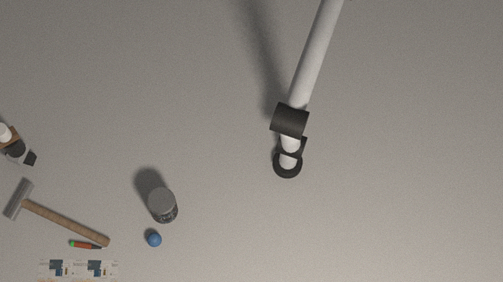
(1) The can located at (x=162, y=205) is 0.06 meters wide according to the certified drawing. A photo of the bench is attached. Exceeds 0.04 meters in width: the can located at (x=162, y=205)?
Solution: yep
